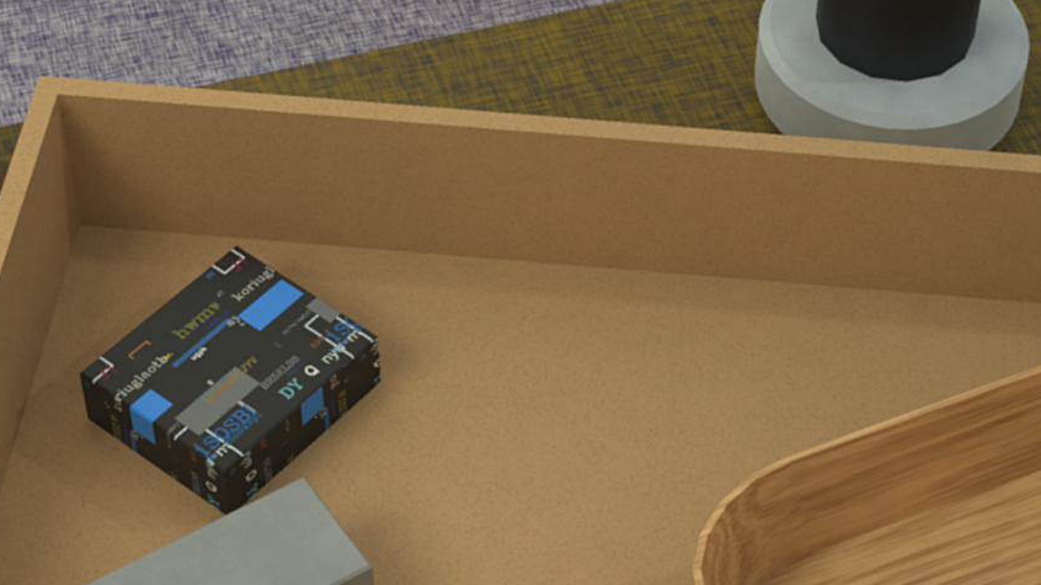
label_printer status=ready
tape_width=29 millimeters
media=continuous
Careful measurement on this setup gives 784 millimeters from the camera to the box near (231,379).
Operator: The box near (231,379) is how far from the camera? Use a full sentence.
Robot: Seen from the camera, the box near (231,379) lies at a depth of 784 millimeters.
